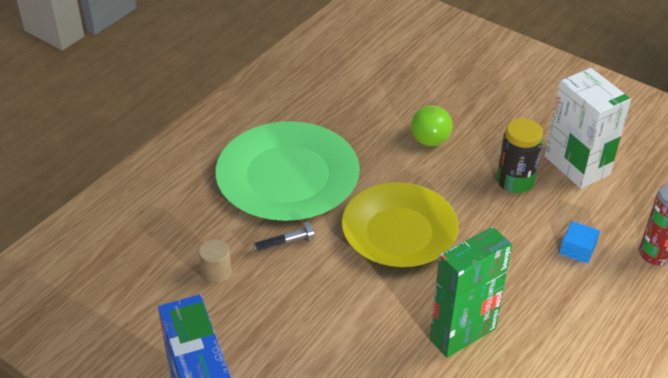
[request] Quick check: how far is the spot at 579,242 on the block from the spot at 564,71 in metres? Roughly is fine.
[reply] Roughly 0.5m
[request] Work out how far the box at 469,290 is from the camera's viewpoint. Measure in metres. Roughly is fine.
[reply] Roughly 1.3m
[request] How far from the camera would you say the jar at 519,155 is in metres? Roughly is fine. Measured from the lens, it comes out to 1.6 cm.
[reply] 1.6 cm can't be right. It looks like about 1.6m.
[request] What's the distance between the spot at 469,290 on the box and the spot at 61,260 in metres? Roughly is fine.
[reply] Roughly 0.6m
